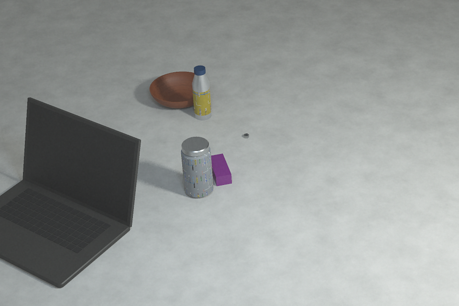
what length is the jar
0.15 metres
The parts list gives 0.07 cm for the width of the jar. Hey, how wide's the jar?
It looks closer to 0.07 metres, so I'd double-check that 0.07 cm.
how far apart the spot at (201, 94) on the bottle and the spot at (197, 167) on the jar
0.34 metres
